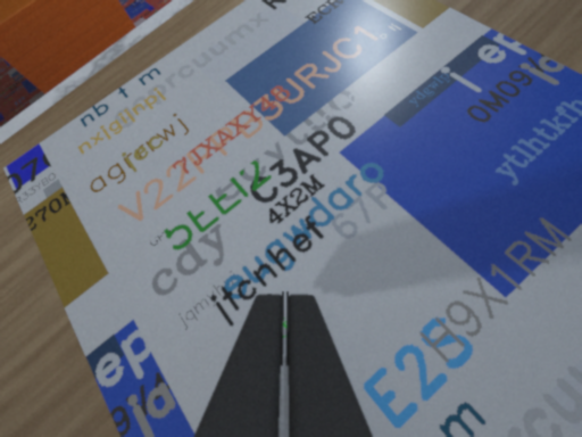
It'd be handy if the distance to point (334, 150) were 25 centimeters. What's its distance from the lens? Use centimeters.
About 12.8 cm.
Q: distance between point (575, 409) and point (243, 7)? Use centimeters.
About 21.3 cm.
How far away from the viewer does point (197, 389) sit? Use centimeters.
About 10.2 cm.
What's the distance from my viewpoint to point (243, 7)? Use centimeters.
About 17.3 cm.
